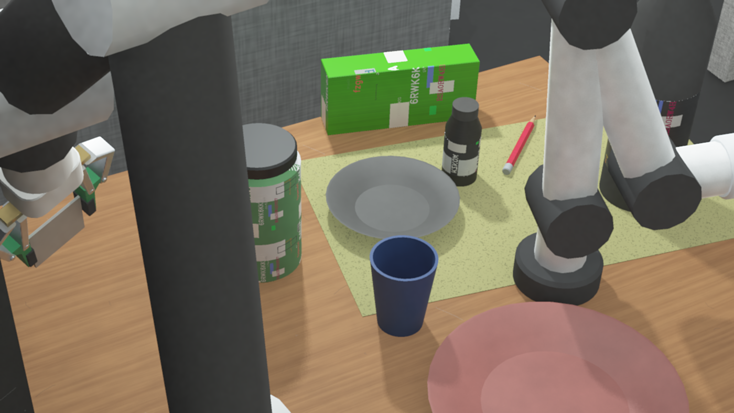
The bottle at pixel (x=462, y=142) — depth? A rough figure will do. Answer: 136 cm.
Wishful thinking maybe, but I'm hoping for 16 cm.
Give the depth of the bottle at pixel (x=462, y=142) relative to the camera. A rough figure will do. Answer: 136 cm.
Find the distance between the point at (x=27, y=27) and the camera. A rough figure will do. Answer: 72 cm.
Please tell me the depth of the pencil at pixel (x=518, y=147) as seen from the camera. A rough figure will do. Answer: 145 cm.
